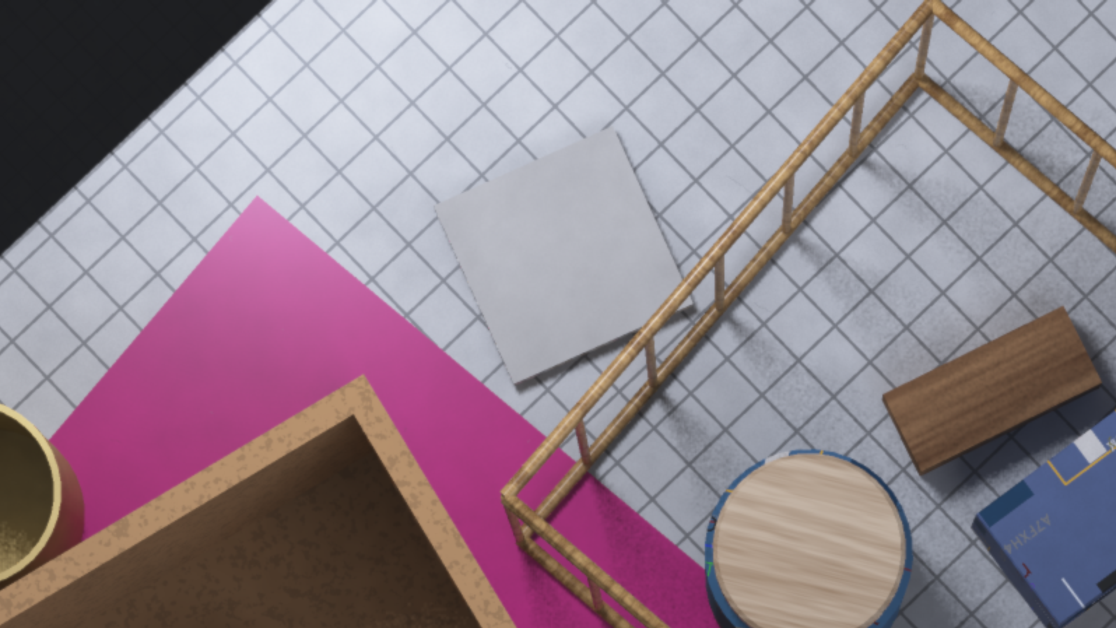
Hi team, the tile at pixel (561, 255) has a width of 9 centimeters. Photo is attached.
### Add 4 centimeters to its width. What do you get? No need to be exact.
13 centimeters

